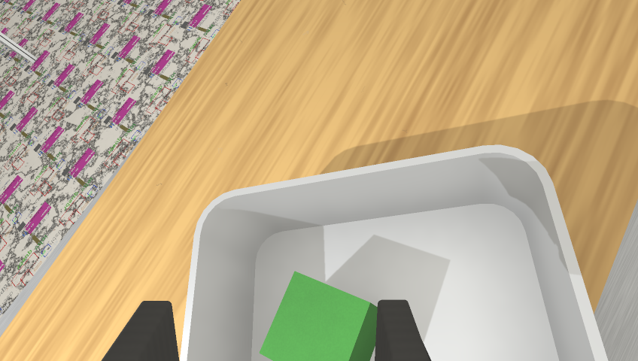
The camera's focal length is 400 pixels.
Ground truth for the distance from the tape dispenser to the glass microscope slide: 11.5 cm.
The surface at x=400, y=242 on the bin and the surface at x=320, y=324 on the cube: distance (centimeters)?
6.8 cm

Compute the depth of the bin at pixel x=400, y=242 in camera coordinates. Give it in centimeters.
21.9 cm

